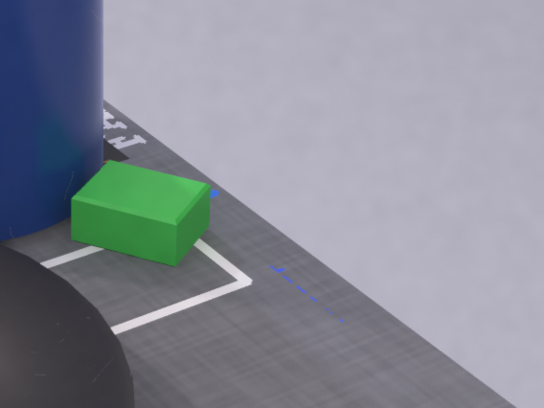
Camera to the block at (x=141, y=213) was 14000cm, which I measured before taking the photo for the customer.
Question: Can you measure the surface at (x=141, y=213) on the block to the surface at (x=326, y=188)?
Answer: about 169cm

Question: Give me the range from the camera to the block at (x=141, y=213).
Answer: Roughly 58cm. The 14000cm figure must have the wrong number or unit.

